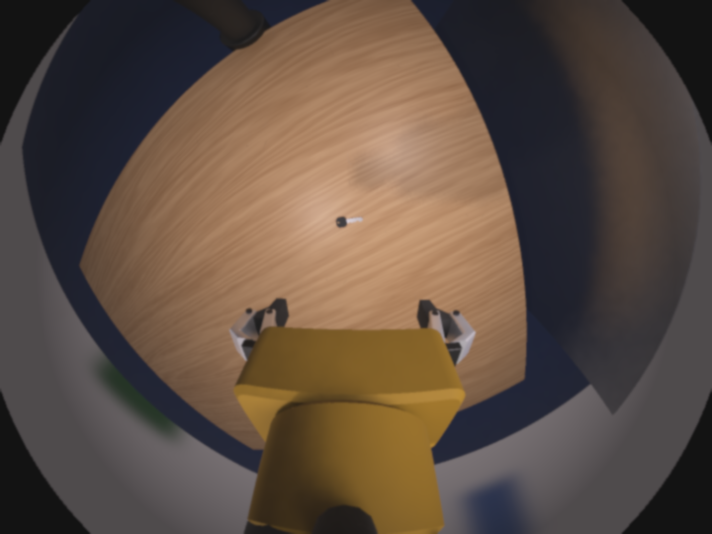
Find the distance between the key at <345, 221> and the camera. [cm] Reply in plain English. Around 39.5 centimetres.
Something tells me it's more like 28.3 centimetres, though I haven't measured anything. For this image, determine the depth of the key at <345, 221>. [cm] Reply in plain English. Somewhere near 39.5 centimetres.
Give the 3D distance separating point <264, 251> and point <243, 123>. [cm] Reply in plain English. The distance is about 24.3 centimetres.
